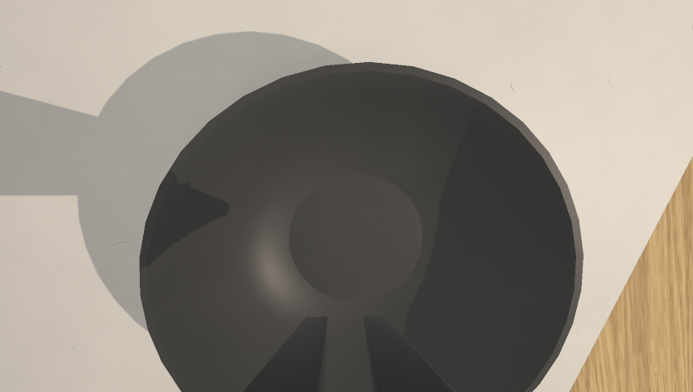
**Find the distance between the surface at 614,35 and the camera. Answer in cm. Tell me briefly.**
21.6cm or so.

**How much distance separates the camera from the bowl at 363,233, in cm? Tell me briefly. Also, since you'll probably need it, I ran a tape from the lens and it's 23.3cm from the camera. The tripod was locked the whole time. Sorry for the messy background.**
23.3cm from the camera.

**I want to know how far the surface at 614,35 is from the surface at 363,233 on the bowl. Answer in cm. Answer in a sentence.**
I get 16cm.

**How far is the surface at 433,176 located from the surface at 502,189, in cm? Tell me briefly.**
Straight line: 3.5cm.

